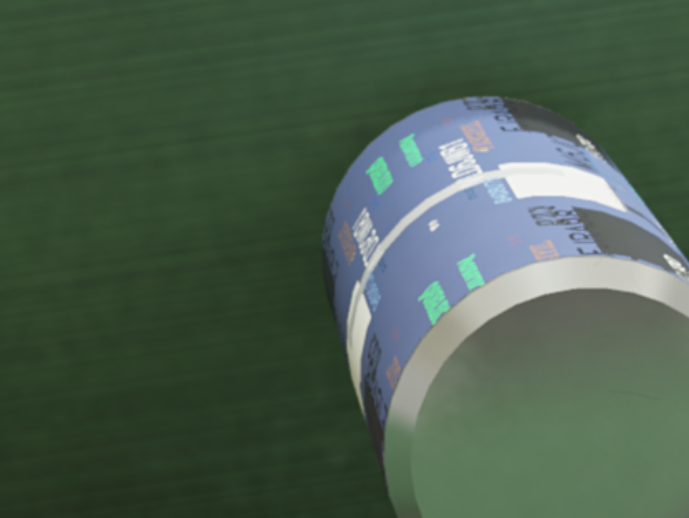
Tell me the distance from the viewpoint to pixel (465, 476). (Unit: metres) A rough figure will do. It's roughly 0.46 m from the lens.
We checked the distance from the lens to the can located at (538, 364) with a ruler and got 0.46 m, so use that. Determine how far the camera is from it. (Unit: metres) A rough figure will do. Based on your figure, 0.46 m.
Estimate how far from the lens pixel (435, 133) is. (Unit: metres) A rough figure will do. That's 0.55 m.
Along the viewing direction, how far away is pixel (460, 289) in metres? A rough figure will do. The depth is 0.46 m.
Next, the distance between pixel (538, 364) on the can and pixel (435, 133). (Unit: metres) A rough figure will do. Straight line: 0.1 m.
